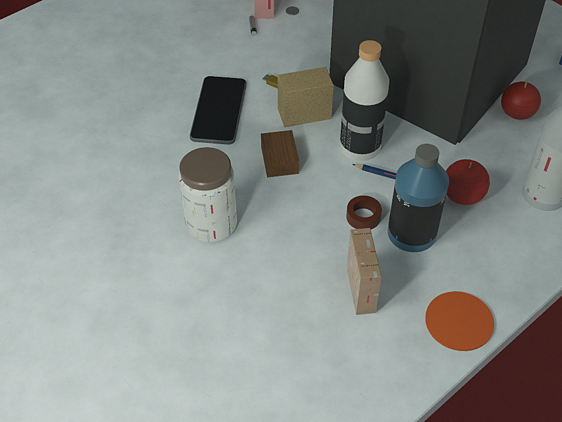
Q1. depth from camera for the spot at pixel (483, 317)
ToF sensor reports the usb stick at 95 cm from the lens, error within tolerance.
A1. About 109.4 cm.

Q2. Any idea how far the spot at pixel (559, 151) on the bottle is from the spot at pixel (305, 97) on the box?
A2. About 38.9 cm.

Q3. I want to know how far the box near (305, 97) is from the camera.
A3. About 128.4 cm.

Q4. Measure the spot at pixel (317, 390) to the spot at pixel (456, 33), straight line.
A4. About 52.6 cm.

